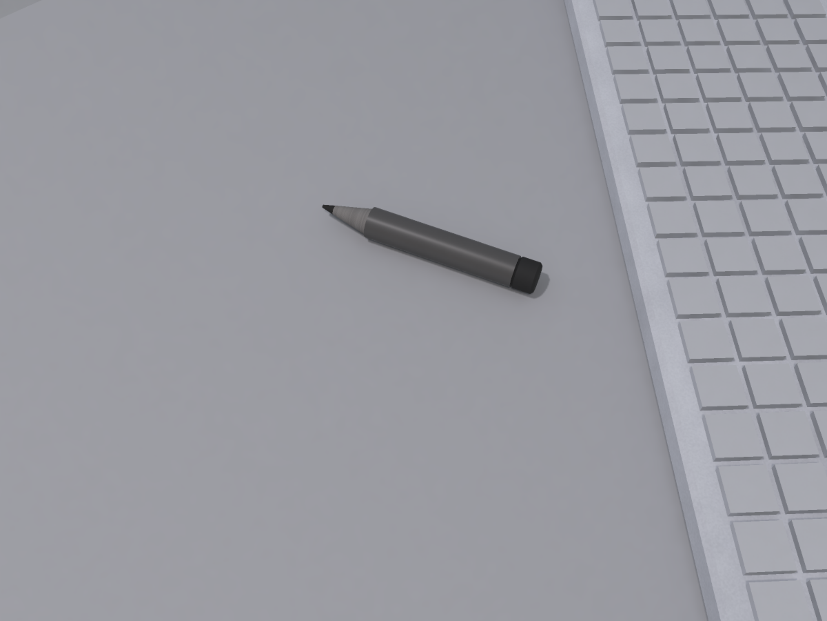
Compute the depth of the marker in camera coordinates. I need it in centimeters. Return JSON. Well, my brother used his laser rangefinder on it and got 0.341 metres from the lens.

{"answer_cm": 34.1}

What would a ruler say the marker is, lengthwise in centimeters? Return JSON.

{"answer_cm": 9.3}

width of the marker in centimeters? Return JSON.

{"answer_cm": 1.3}

